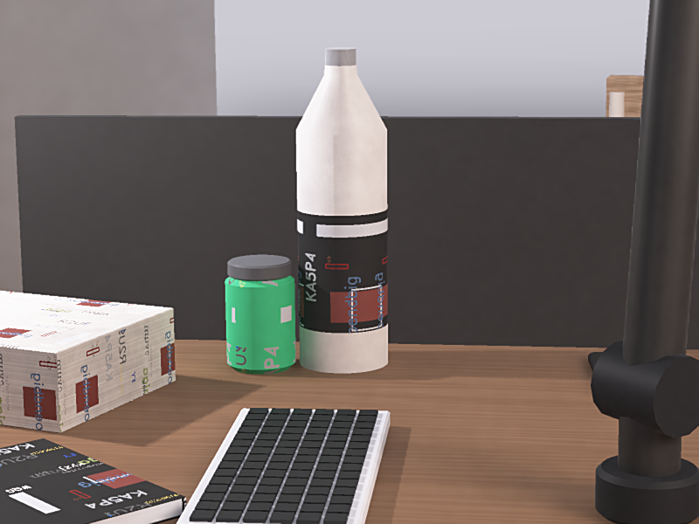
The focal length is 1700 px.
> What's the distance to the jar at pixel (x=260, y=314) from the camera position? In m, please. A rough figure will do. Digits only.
1.6
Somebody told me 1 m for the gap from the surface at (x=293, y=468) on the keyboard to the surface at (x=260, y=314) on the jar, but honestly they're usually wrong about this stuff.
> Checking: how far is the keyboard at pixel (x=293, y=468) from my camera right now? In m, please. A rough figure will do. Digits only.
1.3
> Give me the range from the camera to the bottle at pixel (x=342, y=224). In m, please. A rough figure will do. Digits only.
1.6
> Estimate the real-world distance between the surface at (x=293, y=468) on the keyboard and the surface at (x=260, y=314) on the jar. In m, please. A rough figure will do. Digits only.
0.3
